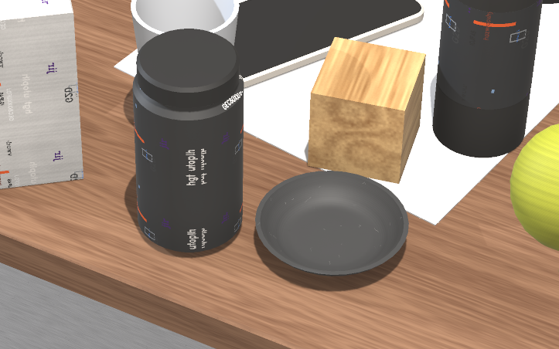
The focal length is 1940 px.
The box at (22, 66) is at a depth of 114.5 centimeters.
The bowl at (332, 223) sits 118.2 centimeters from the camera.
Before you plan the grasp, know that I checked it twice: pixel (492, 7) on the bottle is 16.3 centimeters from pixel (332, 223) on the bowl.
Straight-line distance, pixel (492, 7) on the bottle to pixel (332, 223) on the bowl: 16.3 centimeters.
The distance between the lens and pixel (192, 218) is 114.1 centimeters.
